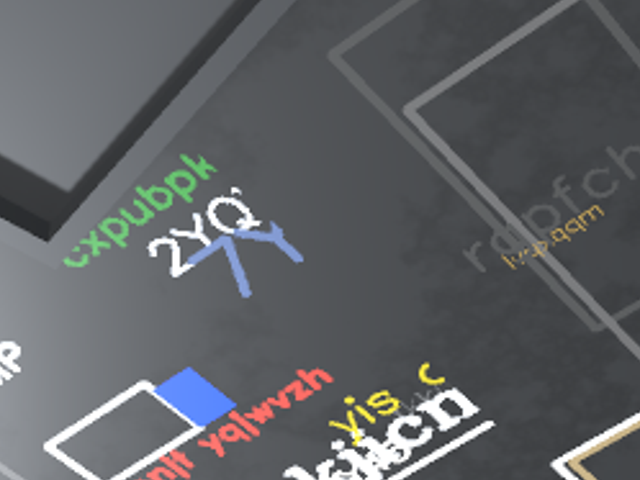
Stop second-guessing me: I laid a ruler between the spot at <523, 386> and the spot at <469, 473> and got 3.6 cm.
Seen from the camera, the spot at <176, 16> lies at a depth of 35.9 cm.
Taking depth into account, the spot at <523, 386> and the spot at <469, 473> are 3.6 cm apart.
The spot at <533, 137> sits 38.6 cm from the camera.
